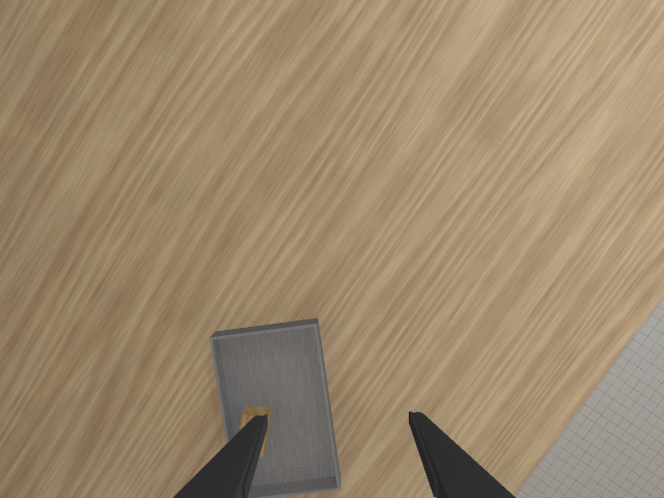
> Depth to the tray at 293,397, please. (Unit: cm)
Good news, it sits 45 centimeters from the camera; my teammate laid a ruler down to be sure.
45 centimeters
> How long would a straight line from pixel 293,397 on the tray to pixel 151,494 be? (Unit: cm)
18.6 centimeters
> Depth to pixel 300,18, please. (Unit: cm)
42.5 centimeters
